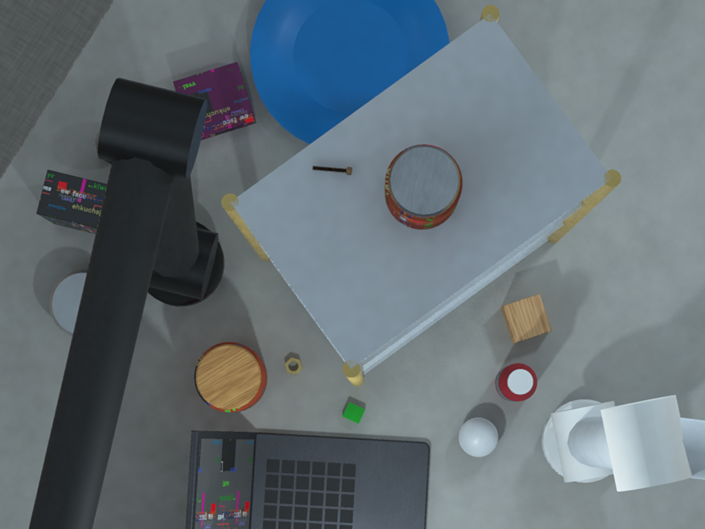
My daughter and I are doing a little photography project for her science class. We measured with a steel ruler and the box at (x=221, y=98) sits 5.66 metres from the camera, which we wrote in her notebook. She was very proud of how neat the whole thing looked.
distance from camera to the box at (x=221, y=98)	5.66 metres
